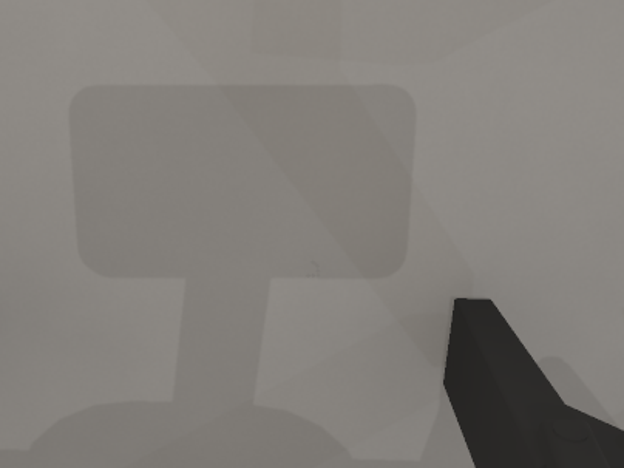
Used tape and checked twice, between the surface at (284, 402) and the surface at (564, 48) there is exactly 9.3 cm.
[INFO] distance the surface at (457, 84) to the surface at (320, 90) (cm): 2.6
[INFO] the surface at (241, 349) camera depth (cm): 16.6
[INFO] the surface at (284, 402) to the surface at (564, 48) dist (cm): 9.3
